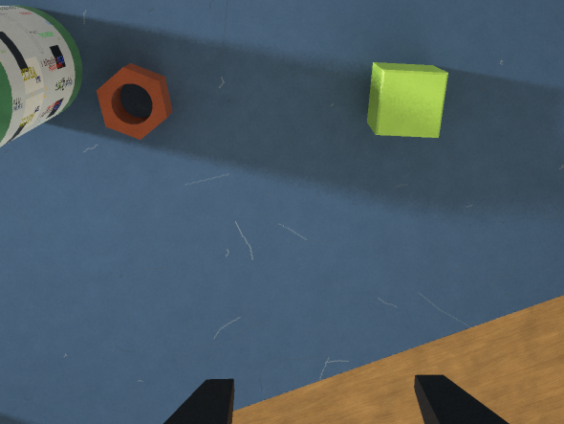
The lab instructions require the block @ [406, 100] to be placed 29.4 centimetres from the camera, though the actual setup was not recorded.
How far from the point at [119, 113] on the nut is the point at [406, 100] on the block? approximately 17.6 centimetres
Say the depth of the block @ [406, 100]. approximately 33.7 centimetres
